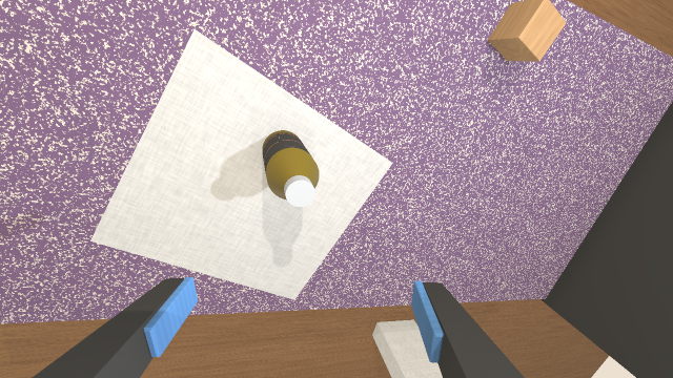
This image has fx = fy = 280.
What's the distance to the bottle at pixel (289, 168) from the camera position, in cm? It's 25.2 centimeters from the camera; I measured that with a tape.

25.2 centimeters

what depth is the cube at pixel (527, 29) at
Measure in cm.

32.8 centimeters

